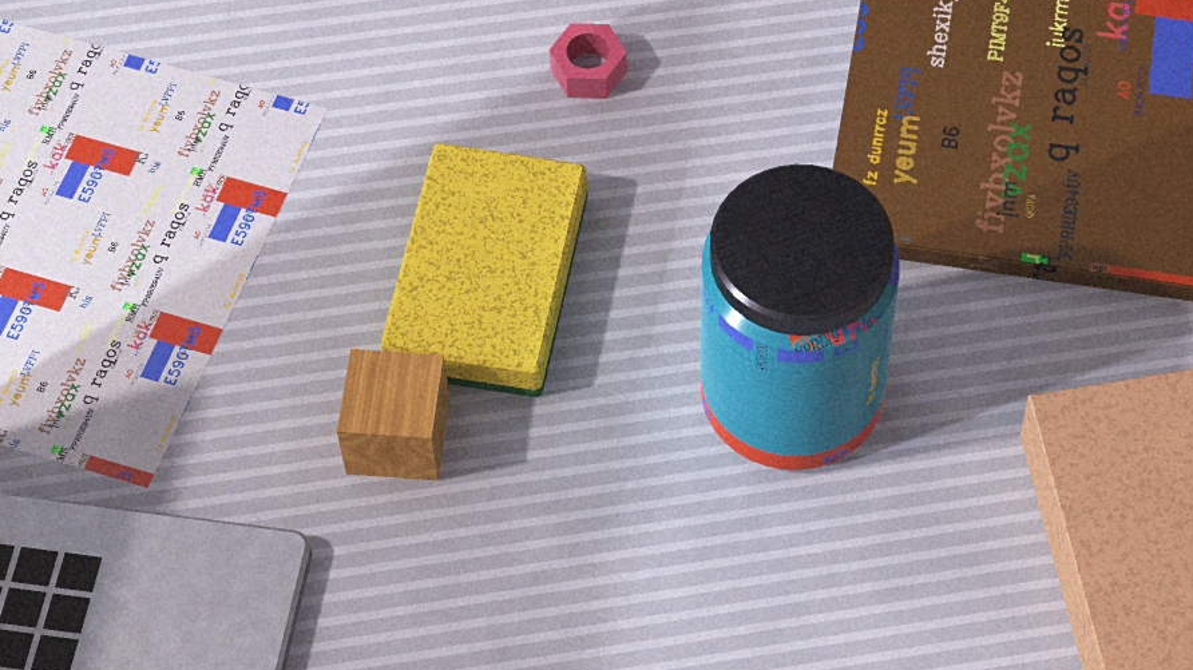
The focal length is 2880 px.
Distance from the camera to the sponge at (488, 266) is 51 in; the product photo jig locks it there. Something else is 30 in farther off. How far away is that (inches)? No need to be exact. 81 in.
